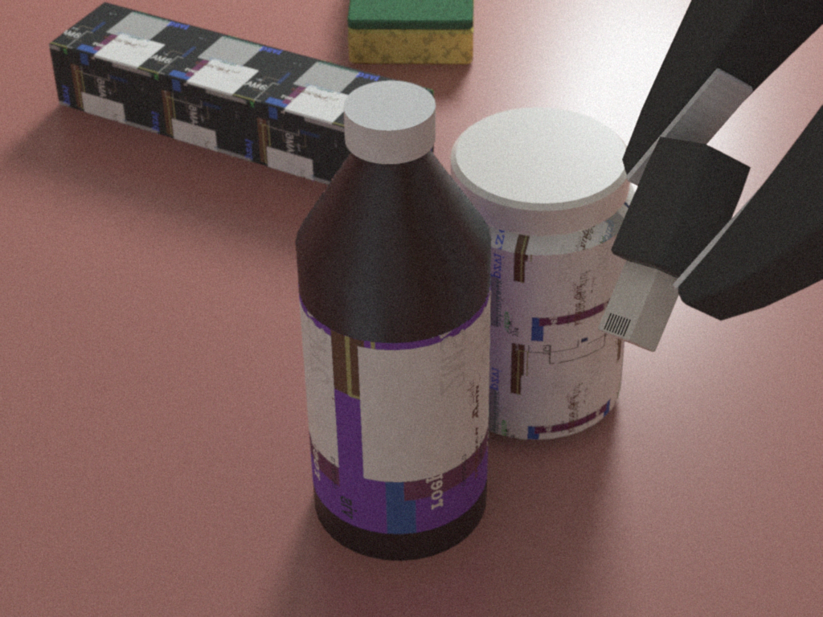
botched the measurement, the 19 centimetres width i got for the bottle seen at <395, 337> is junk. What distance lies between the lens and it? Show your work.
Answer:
Physical size ≈ 6.6 cm
Endpoints: (300, 320), (489, 320)
Size in pixels = 489 - 300 = 189 px
Focal length ≈ 1700 px
Depth = focal length × physical size / size in pixels = 1700 × 6.6 / 189 = 59.4 cm
